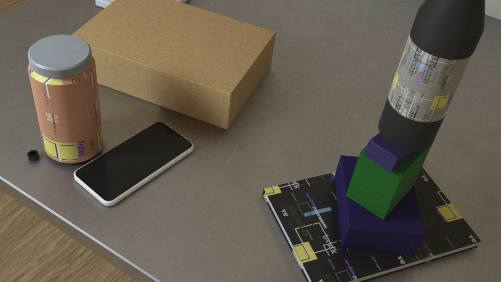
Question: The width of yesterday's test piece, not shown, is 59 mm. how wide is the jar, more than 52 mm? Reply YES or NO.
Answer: YES.

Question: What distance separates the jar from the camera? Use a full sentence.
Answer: The depth at the jar is 645 mm.

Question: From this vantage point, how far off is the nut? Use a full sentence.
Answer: The range from the camera to the nut is 727 mm.

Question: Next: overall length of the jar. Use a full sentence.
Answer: The longest visible dimension of the jar is 160 mm.

